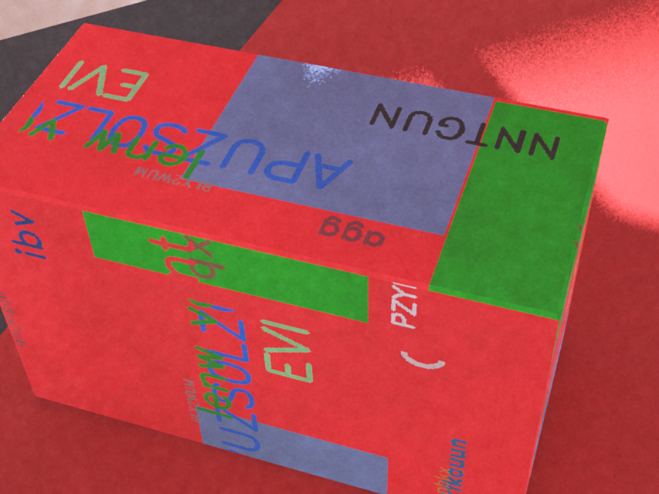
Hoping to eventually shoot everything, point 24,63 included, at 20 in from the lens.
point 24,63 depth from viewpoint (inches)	16
